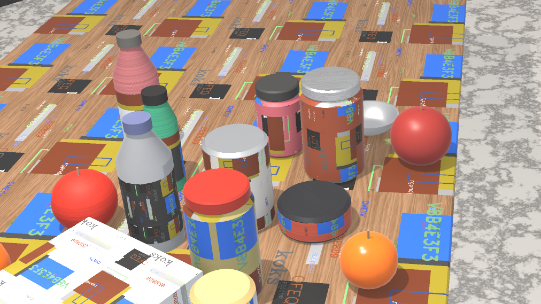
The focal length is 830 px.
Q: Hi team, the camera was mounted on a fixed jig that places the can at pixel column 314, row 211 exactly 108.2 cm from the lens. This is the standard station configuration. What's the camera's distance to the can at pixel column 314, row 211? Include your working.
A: Depth = 108.2 cm (given)
There's nothing to calculate: the depth is 108.2 cm.
